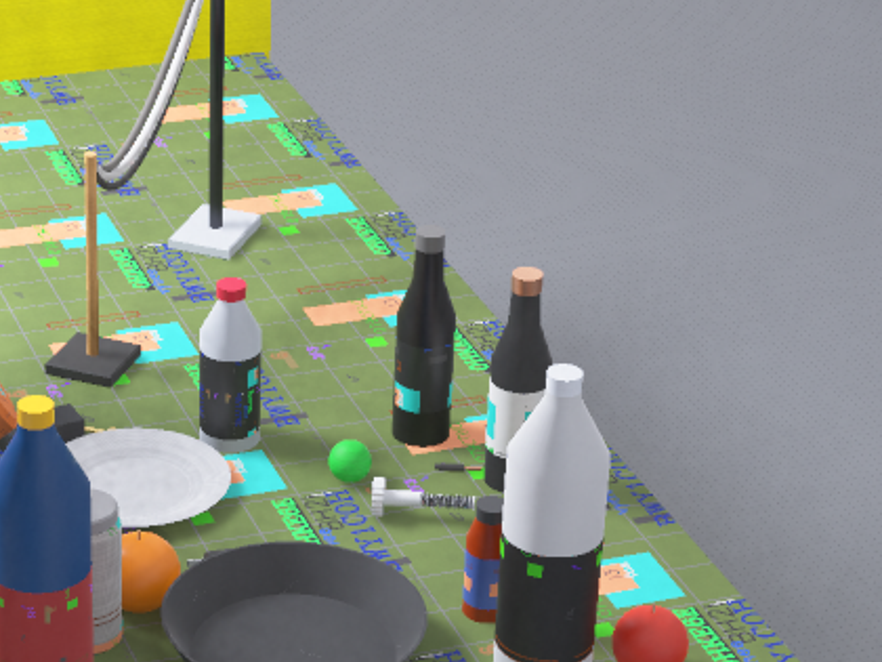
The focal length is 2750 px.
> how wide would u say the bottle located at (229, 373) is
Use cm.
6 cm.
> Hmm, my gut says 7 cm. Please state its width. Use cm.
6 cm.
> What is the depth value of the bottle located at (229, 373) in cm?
276 cm.
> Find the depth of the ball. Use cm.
273 cm.
